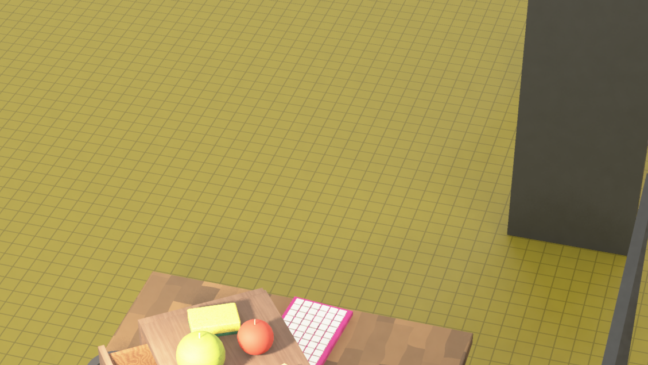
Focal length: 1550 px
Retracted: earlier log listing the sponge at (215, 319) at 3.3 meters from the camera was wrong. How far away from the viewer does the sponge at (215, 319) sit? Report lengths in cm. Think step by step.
Actual span ≈ 5.8 cm
Opposite edges: (212, 305), (216, 336)
Span in the image = sqrt((216 - 212)^2 + (336 - 305)^2) = 31 px
Depth = focal length * actual span / span in the image = 1550 * 5.8 / 31 = 290.0 cm
